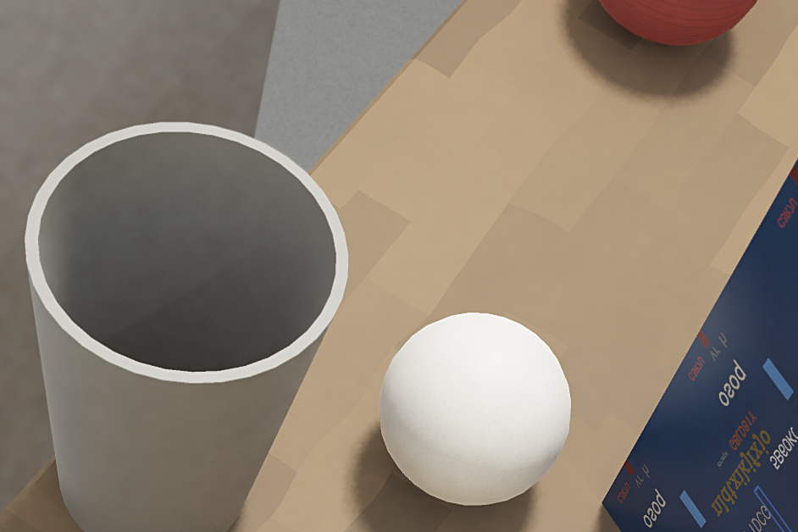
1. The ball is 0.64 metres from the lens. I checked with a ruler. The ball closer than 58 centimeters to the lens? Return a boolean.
False
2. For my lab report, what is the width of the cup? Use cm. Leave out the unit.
9
